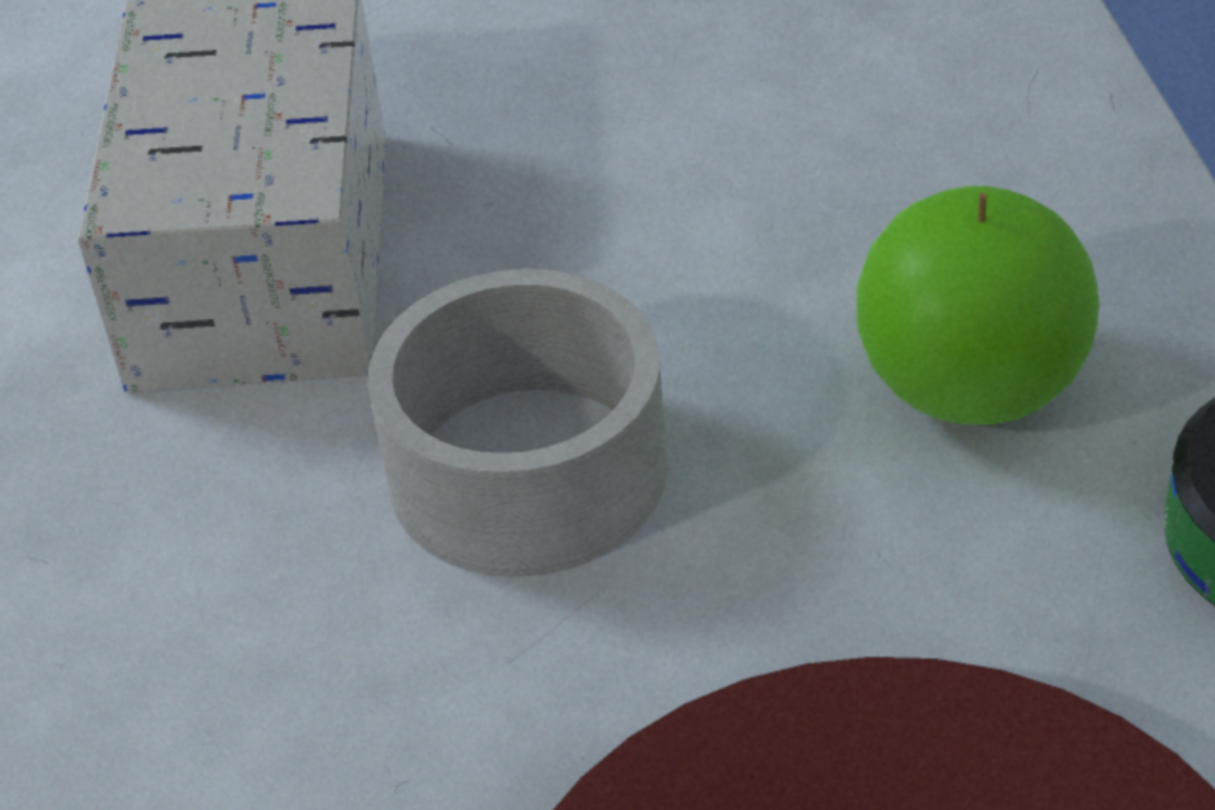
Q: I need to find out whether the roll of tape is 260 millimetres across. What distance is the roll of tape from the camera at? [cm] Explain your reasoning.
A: True span ≈ 8.8 cm
Edges: (380, 450), (661, 394)
Span in the image = sqrt((661 - 380)^2 + (450 - 394)^2) = 287 px
Focal length ≈ 2330 px
Depth = focal length * true span / span in the image = 2330 * 8.8 / 287 = 71.4 cm
